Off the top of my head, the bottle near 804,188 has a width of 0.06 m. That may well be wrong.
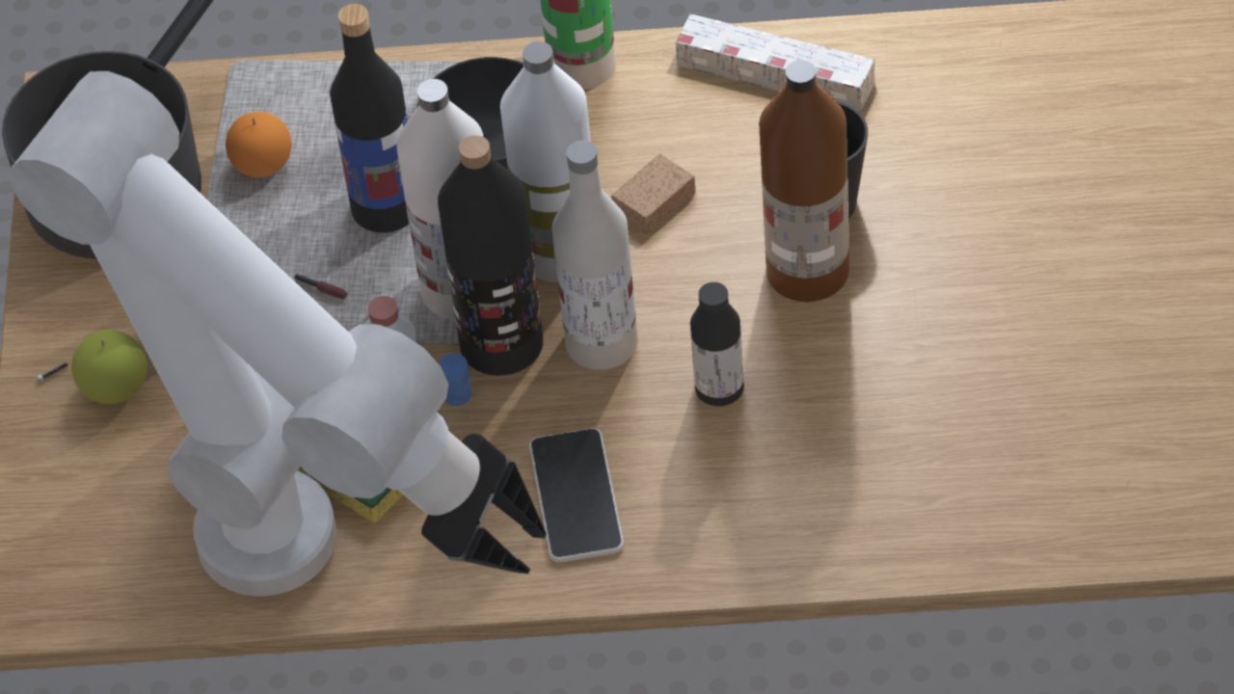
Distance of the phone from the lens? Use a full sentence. In camera coordinates, the phone has a depth of 3.79 m.
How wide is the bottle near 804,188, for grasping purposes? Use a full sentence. The bottle near 804,188 measures 0.09 m across.
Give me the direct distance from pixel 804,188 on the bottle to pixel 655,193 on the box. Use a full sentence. In the real scene, pixel 804,188 on the bottle and pixel 655,193 on the box are separated by 0.26 m, point to point.
